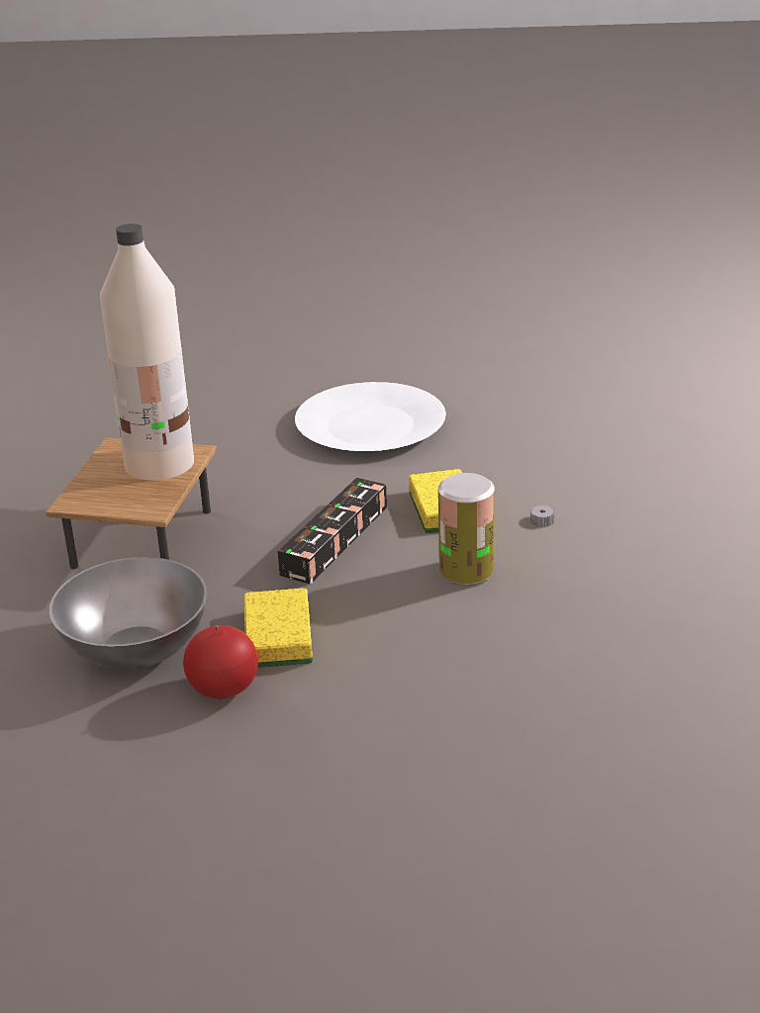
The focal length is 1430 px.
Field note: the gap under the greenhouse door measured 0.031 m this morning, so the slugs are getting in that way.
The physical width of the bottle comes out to 0.09 m.
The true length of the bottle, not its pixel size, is 0.32 m.
